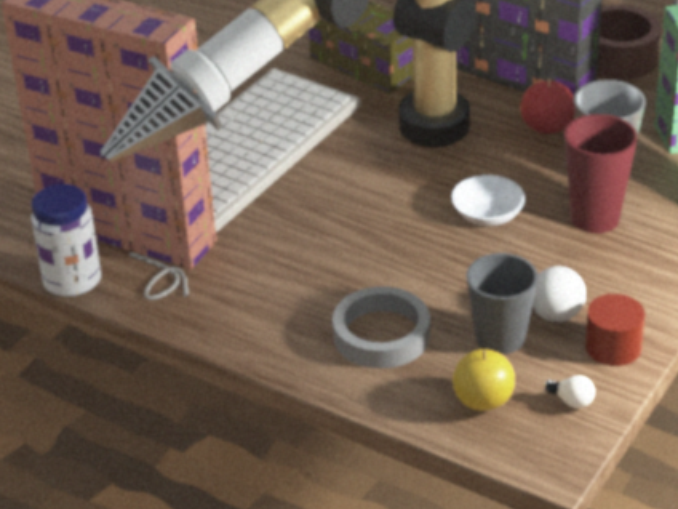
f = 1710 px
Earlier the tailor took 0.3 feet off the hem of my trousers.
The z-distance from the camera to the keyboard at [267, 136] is 6.6 feet.
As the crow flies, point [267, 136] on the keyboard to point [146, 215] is 0.8 feet.
